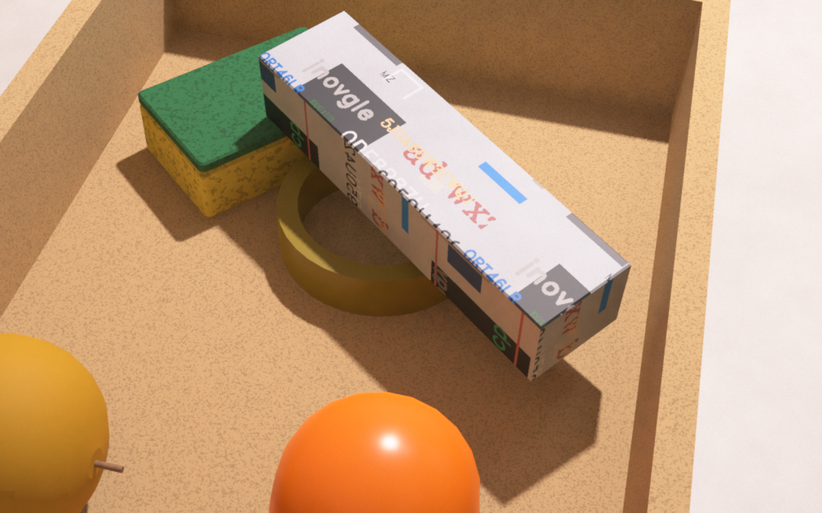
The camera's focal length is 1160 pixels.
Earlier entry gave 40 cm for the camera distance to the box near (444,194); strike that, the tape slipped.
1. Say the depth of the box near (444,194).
46.4 cm
